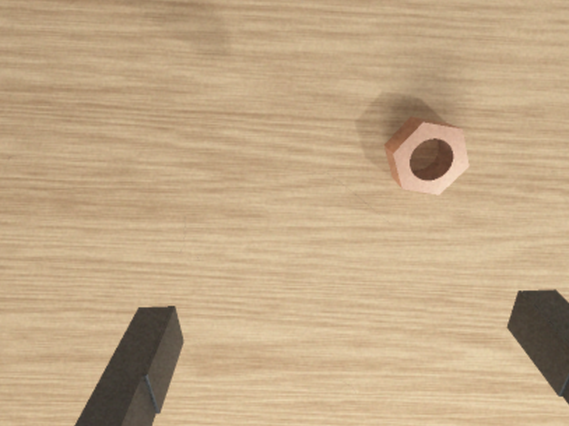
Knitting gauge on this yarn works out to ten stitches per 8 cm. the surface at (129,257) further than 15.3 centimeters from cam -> yes
